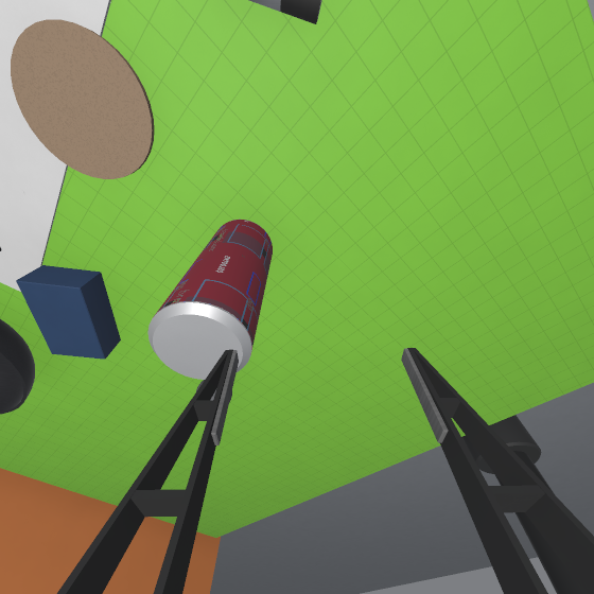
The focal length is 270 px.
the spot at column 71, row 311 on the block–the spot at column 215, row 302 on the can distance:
8.3 inches
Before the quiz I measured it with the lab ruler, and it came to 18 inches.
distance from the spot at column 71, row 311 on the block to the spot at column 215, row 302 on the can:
18 inches
